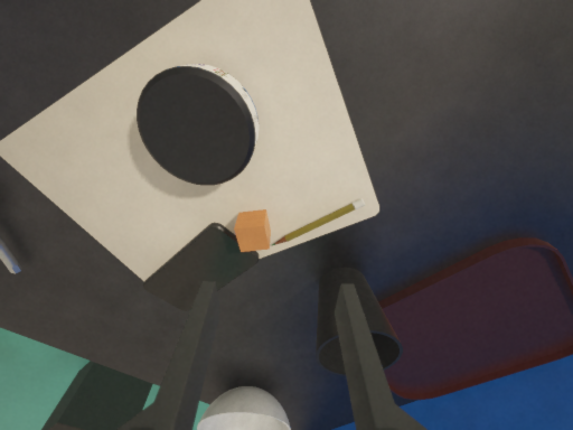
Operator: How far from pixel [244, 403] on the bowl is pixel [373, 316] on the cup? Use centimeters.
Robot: 31.1 centimeters.
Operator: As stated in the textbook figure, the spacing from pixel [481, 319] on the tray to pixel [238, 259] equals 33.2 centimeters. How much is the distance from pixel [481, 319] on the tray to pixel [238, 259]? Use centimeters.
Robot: 33.2 centimeters.
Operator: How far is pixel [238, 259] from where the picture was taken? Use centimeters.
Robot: 27.4 centimeters.
